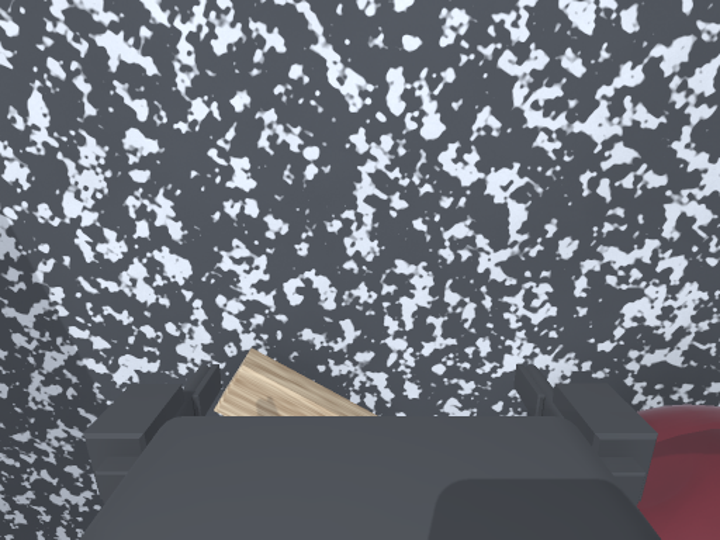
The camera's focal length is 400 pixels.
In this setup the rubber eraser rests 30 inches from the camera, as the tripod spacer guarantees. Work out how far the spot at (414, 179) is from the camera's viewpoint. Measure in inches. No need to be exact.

6 inches

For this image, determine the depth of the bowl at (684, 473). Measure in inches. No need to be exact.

8 inches

